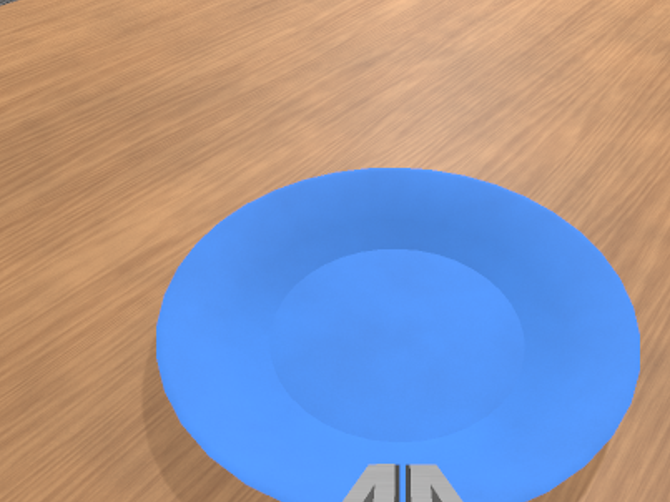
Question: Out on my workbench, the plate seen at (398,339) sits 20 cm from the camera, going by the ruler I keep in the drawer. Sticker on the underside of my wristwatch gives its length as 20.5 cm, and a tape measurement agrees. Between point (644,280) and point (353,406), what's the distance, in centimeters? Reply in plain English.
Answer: 11.2 cm

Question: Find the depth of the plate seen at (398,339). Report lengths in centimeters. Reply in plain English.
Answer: The depth is 20 cm.

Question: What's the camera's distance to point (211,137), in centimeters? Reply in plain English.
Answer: 29.7 cm.

